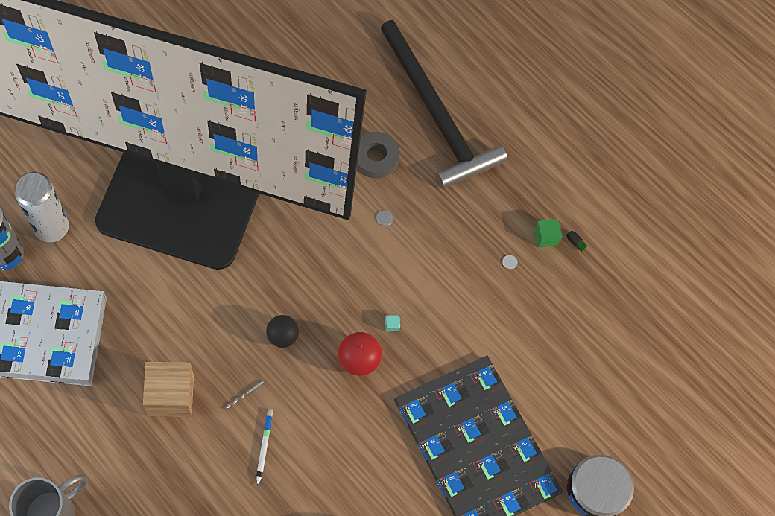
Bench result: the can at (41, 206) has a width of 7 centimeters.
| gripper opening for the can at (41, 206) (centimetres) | 7 |
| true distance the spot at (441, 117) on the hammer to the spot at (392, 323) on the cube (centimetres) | 48 |
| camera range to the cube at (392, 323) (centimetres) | 217 |
